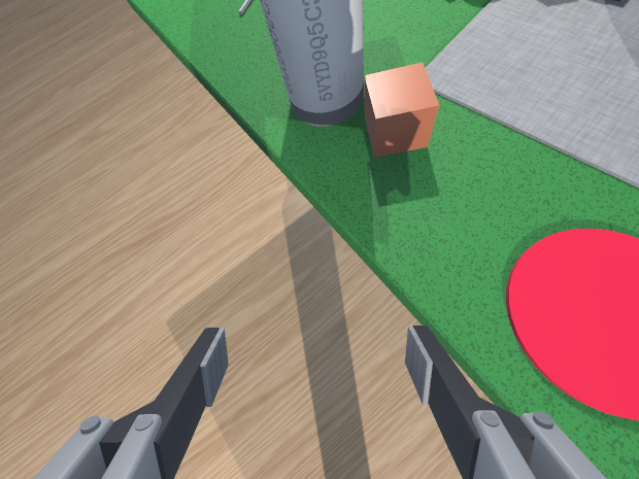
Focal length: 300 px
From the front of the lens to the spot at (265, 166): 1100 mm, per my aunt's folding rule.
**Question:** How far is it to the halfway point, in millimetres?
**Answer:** 550 mm.

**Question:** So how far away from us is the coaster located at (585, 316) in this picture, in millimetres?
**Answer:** 170 mm.

